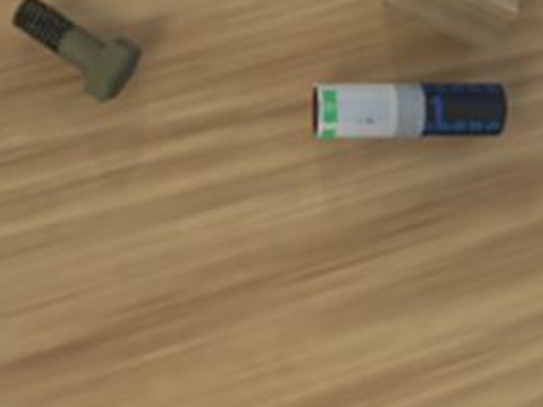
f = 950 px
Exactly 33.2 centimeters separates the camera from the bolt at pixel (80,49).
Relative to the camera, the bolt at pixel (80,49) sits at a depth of 33.2 centimeters.
